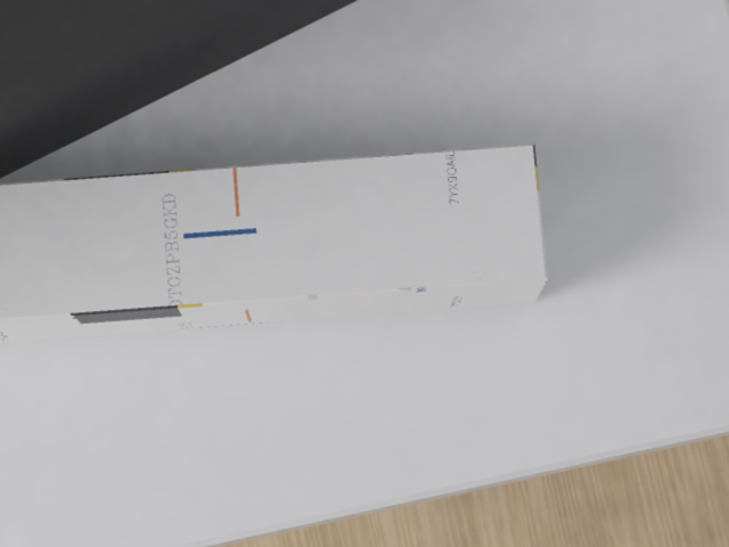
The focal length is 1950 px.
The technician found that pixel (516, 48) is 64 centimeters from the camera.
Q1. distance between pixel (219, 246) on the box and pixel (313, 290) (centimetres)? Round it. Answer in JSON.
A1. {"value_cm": 3}

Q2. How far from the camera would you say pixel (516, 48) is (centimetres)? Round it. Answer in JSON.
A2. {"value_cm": 64}

